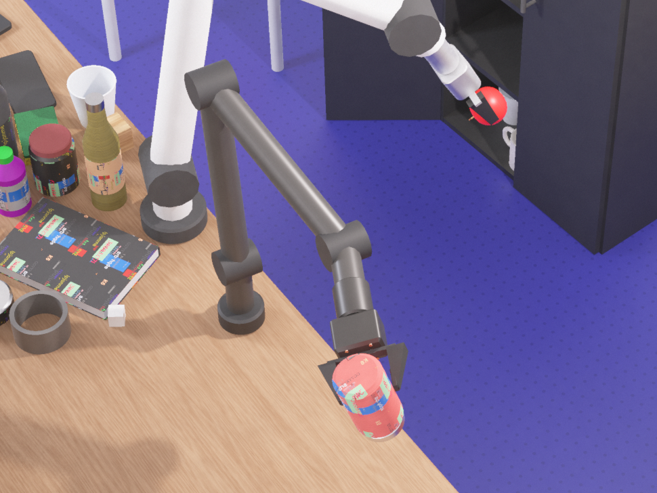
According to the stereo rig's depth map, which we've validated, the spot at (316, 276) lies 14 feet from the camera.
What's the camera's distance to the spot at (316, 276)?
14 feet.
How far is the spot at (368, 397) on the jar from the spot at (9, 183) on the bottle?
Approx. 3.1 feet.
